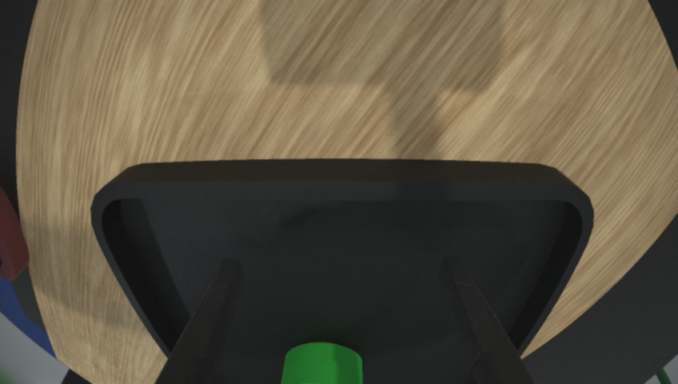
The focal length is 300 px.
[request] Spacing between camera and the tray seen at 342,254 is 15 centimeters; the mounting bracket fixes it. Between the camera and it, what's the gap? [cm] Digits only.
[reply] 15
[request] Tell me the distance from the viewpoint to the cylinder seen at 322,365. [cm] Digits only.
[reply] 17
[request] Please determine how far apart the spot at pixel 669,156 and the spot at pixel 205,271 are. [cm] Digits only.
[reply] 32
